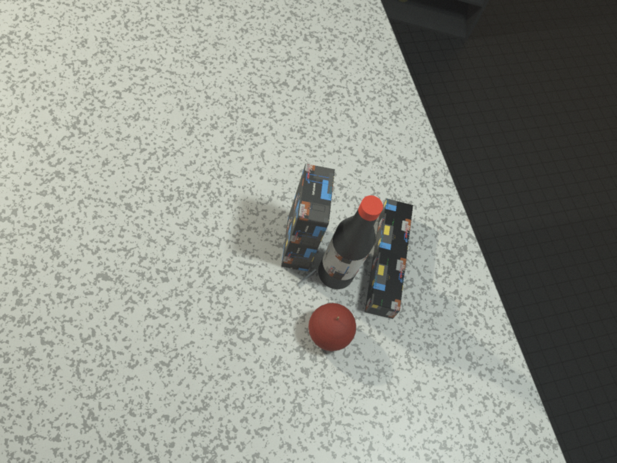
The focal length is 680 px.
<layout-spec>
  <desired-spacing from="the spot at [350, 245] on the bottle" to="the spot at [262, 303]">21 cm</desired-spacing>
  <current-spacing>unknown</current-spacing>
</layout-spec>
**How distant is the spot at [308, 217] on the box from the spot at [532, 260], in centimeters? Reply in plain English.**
The straight-line distance between the spot at [308, 217] on the box and the spot at [532, 260] is 144.3 cm.

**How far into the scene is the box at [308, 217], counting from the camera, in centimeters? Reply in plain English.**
Seen from the camera, the box at [308, 217] lies at a depth of 95.5 cm.

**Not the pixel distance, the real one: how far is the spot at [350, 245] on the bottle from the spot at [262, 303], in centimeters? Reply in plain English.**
Straight-line distance, the spot at [350, 245] on the bottle to the spot at [262, 303]: 18.8 cm.

